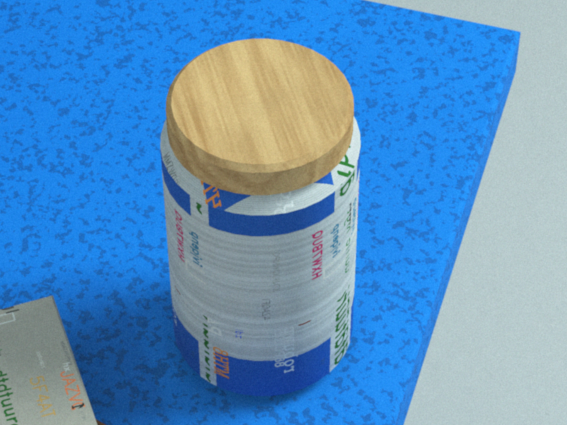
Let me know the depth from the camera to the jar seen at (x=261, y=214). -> 0.615 m.
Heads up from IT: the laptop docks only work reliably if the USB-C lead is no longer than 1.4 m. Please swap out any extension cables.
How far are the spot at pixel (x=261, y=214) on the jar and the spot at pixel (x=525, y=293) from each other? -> 0.914 m.
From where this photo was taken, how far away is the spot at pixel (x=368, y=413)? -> 0.694 m.
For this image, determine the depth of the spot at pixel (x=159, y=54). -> 0.824 m.
